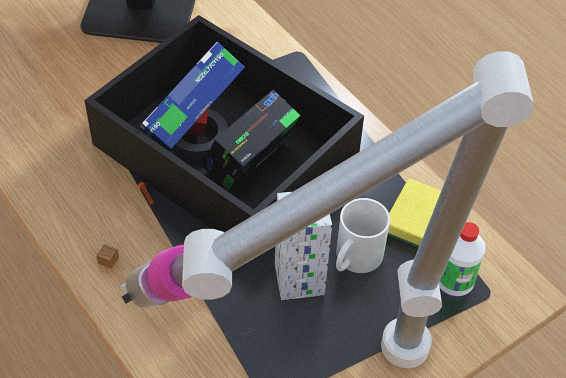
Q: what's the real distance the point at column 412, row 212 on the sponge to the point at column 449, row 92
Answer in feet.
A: 5
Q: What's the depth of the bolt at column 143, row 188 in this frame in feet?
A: 6
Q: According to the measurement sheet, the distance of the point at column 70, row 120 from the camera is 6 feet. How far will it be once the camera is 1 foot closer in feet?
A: 5
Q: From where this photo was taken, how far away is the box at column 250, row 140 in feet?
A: 5
